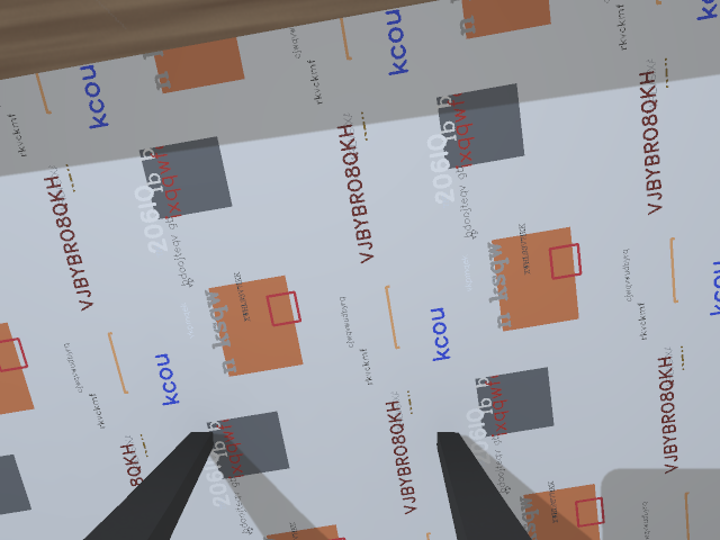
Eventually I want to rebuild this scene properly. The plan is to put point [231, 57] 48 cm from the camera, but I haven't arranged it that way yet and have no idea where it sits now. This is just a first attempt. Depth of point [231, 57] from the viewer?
approximately 12.7 cm
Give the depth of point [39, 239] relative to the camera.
approximately 13.5 cm
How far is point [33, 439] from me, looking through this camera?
approximately 14.5 cm
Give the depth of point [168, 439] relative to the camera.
approximately 14.6 cm
